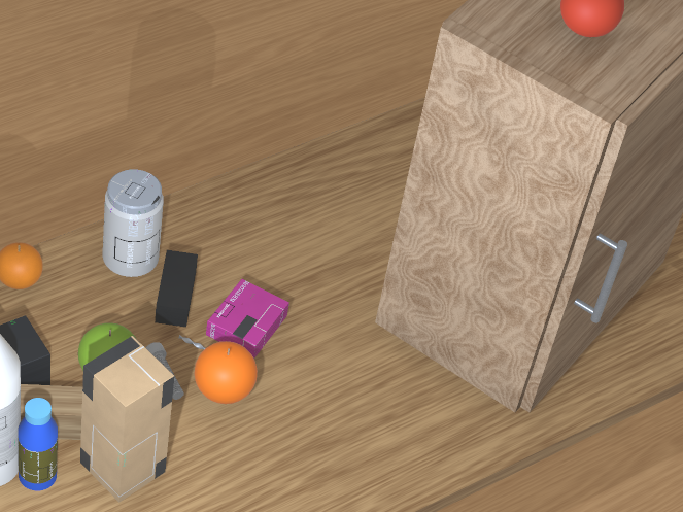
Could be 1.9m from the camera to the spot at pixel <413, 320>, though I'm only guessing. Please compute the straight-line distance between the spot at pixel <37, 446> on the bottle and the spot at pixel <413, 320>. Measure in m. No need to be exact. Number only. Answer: 0.5
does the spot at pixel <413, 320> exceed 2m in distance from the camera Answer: Yes.
